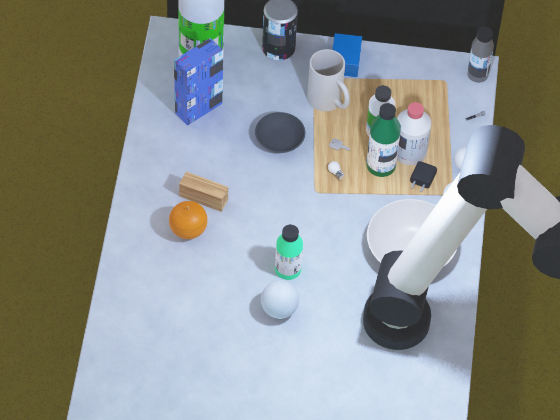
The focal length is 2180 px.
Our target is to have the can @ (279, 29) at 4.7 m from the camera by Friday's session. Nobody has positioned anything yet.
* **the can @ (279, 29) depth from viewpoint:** 4.2 m
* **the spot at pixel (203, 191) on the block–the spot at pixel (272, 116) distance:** 0.2 m
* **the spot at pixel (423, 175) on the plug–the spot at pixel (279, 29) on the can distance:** 0.4 m
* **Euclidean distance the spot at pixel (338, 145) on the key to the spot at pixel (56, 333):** 0.9 m
